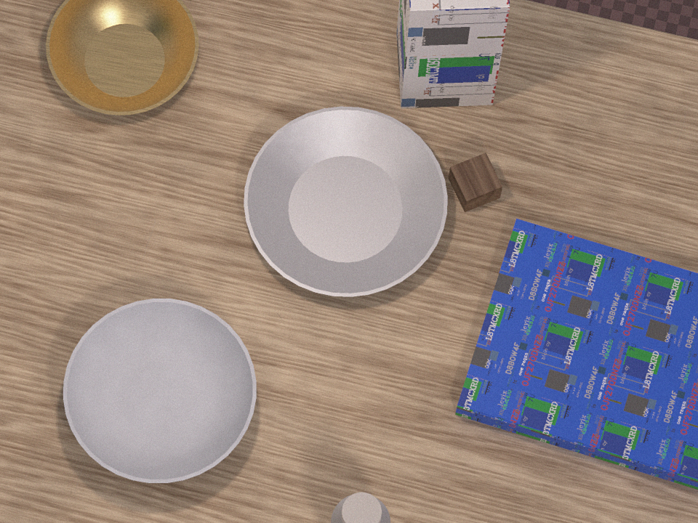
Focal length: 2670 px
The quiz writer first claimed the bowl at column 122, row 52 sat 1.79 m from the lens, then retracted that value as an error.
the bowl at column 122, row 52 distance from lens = 2.24 m
